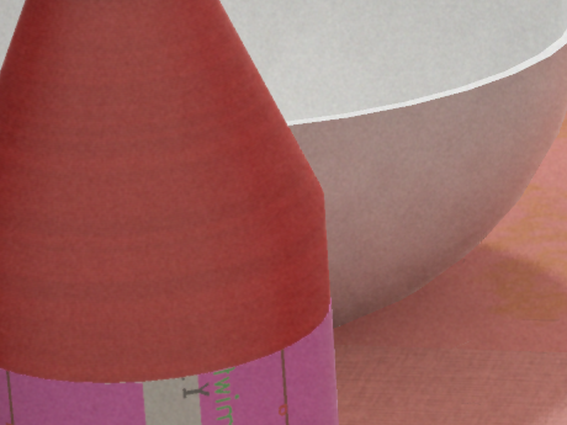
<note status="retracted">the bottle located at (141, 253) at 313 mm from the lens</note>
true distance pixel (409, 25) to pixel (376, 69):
15 mm
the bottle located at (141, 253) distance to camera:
406 mm
